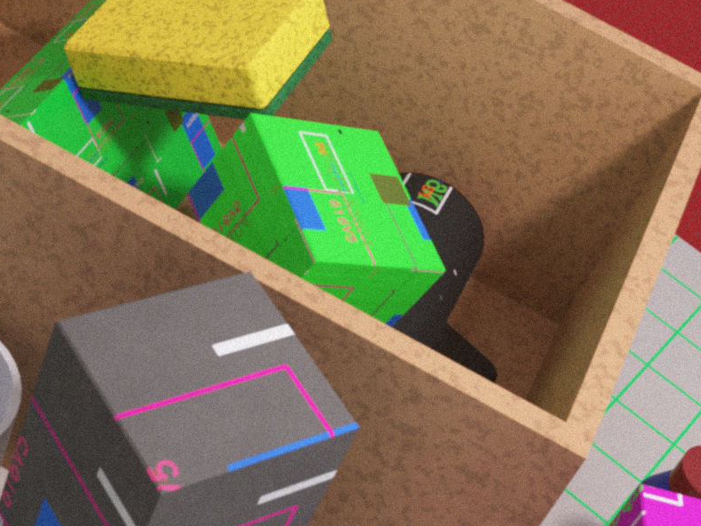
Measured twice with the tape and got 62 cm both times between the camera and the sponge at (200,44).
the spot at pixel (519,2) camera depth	67.6 cm
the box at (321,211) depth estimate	59.3 cm
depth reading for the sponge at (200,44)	62 cm
